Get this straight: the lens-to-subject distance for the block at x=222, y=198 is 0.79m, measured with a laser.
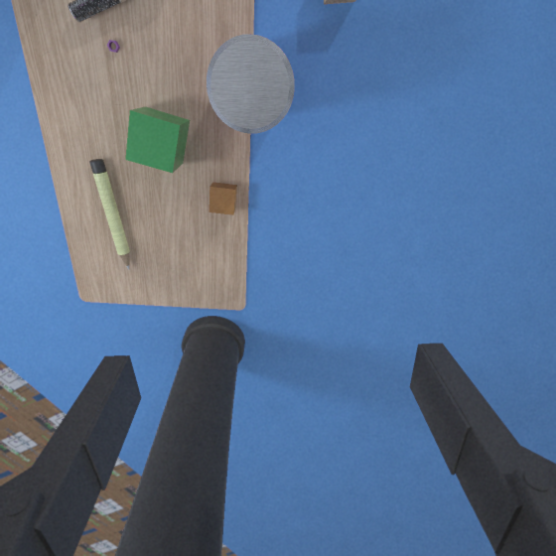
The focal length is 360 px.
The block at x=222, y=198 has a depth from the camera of 0.79m.
